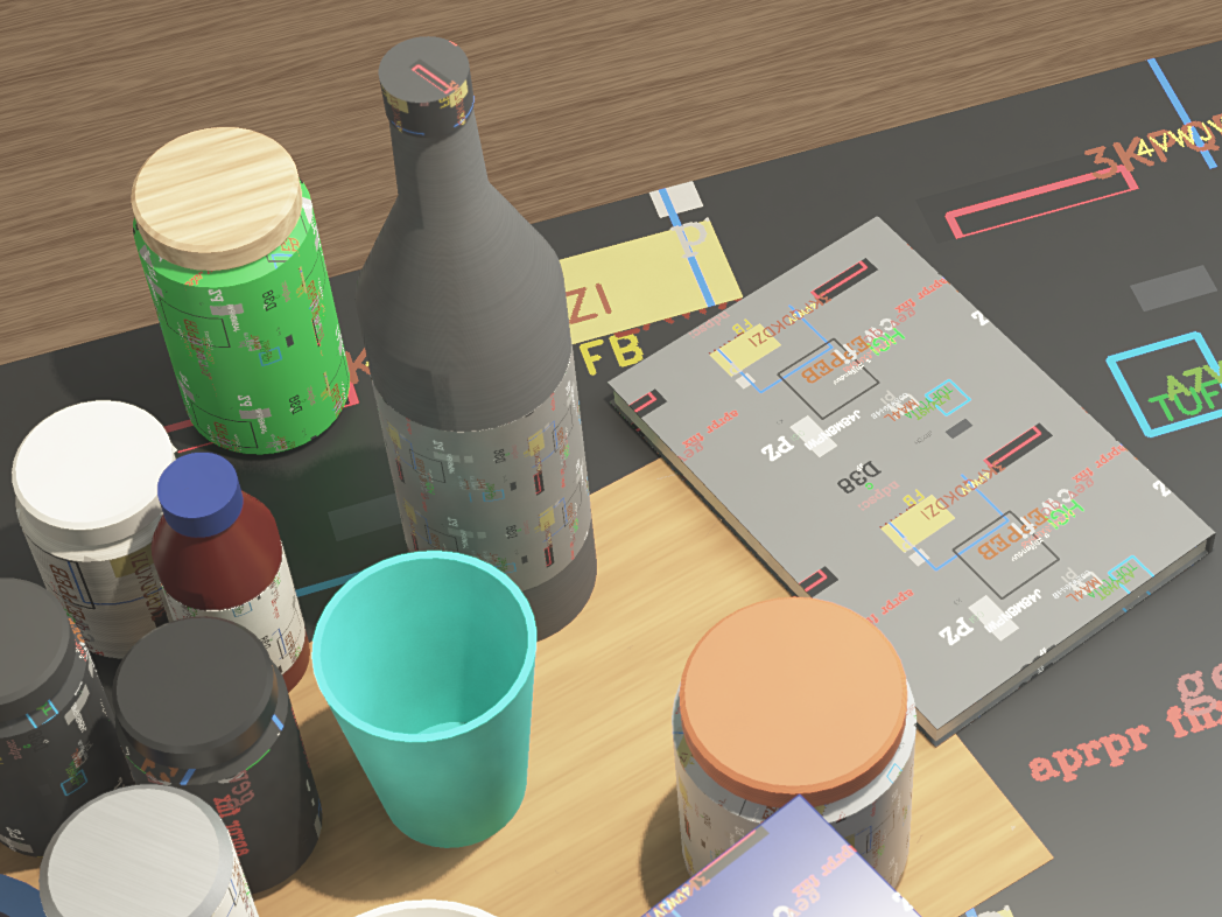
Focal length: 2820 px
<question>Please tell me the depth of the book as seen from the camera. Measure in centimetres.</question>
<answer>118.9 cm</answer>
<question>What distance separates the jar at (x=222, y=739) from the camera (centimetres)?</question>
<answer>100.2 cm</answer>
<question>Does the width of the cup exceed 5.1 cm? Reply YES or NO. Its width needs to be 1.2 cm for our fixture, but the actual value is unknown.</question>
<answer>YES</answer>
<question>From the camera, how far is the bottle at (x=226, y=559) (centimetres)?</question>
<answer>106.5 cm</answer>
